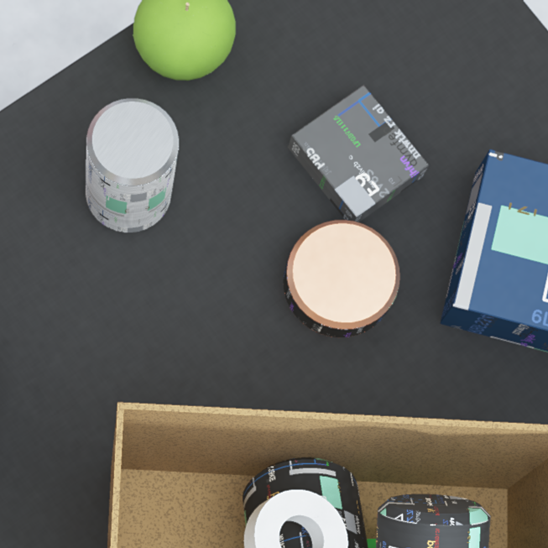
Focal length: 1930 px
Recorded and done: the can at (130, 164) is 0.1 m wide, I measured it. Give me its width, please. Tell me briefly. 0.1 m wide.
